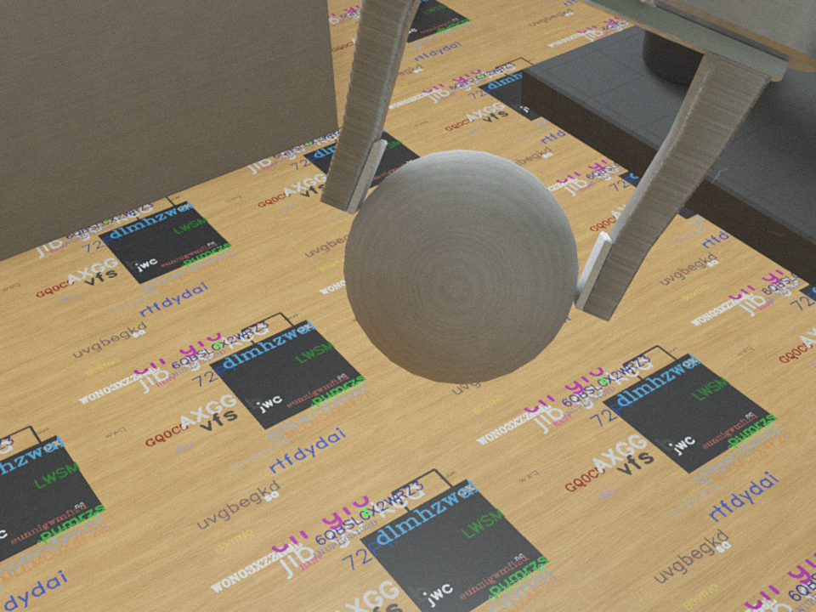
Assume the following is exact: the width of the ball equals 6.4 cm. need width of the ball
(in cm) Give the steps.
Physical span ~ 6.4 cm (as stated)
So the width is 6.4 cm.
